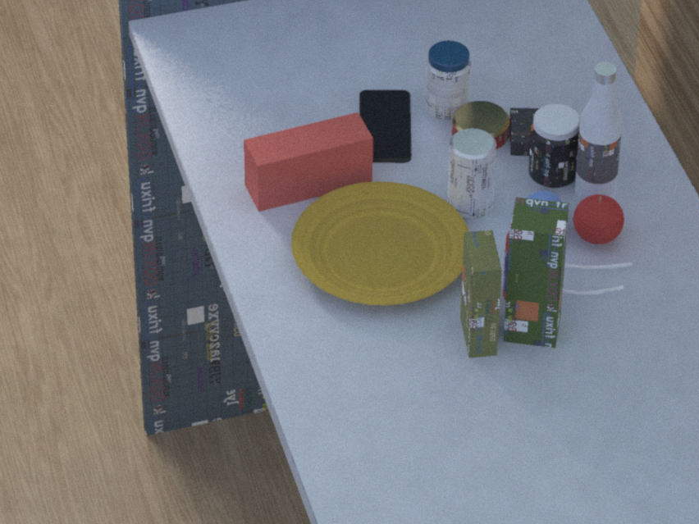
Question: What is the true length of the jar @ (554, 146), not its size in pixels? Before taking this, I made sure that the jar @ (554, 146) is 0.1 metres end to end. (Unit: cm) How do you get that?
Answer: True size ≈ 10.0 cm (as stated)
No estimate is needed, so the answer is 10.0 cm.
